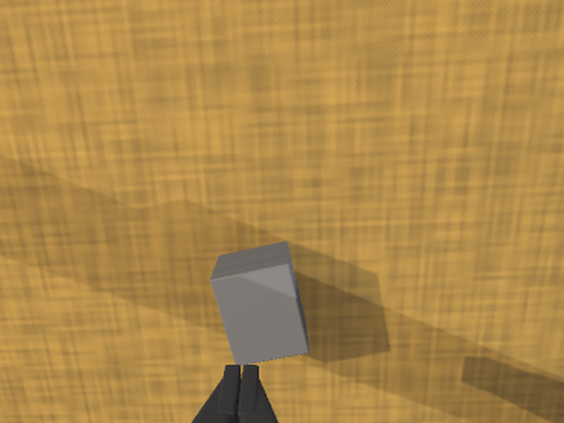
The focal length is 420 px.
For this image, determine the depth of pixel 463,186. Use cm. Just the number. 20.9
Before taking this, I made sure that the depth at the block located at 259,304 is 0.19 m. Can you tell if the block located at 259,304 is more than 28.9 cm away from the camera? no
